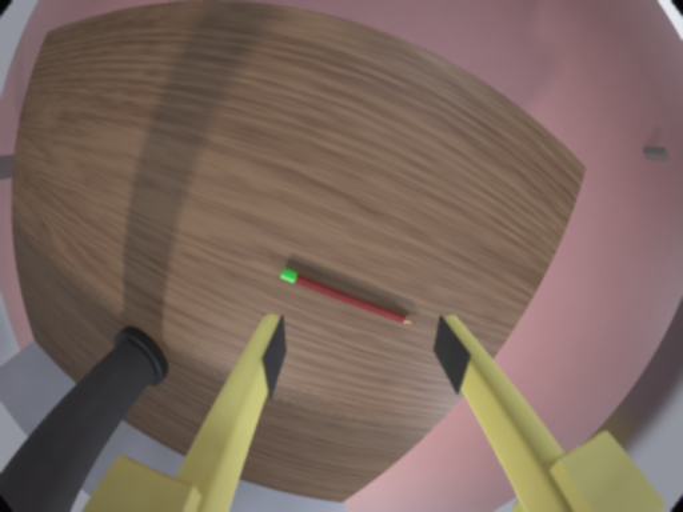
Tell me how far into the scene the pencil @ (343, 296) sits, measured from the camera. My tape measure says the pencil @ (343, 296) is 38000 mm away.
It looks closer to 222 mm, so I'd double-check that 38000 mm.
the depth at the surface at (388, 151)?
194 mm.
